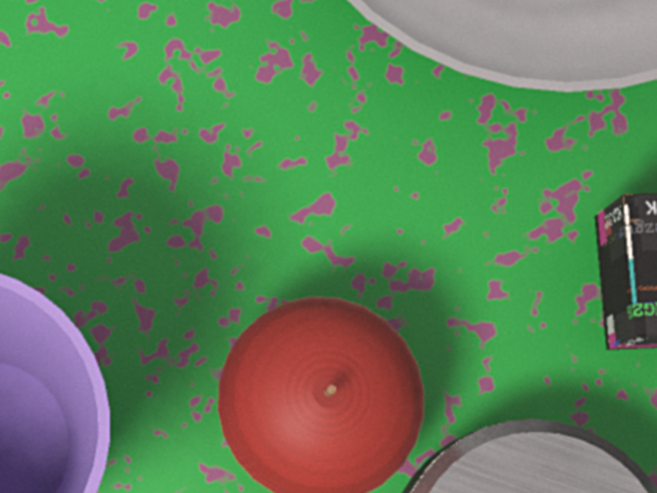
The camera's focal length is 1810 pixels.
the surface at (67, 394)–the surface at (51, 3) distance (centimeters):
13.7
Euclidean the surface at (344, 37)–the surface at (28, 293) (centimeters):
17.1
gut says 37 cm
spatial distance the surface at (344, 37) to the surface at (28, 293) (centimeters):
17.1
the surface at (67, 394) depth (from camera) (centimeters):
53.7
